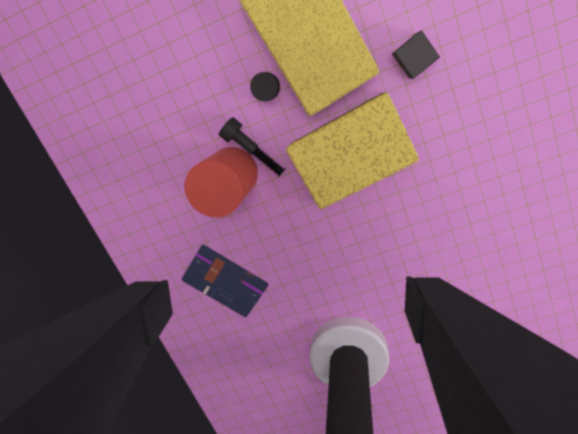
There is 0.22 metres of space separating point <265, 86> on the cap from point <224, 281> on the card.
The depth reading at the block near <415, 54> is 0.342 metres.
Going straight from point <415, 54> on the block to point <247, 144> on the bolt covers 0.171 metres.
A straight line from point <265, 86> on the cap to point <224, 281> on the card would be 0.22 metres long.
